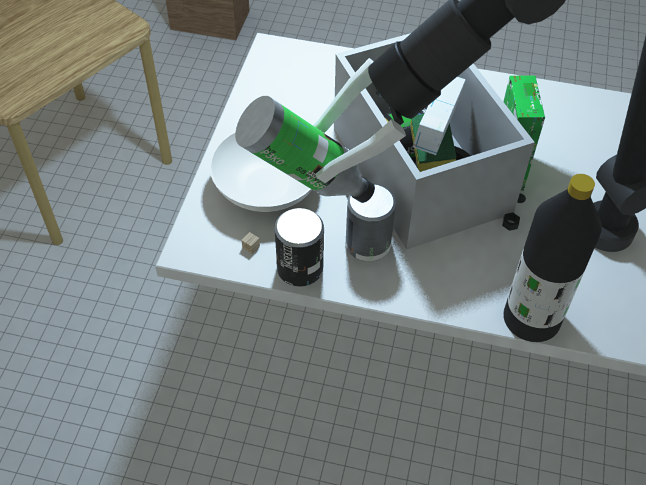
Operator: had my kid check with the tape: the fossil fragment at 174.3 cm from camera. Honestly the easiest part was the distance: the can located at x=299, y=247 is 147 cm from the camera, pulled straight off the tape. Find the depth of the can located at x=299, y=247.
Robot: 147 cm
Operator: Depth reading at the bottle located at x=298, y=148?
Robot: 113.6 cm
